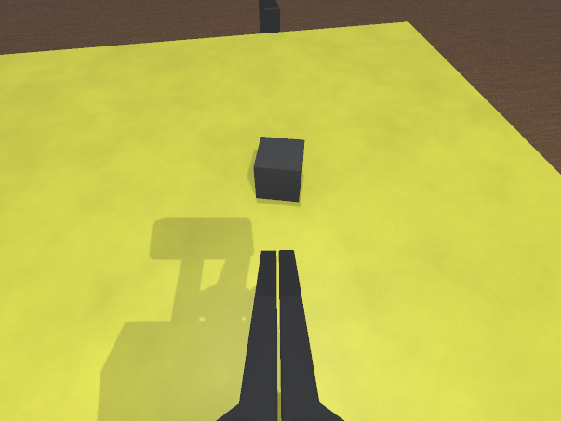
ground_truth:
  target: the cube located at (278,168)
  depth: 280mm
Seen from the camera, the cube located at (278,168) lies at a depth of 280mm.
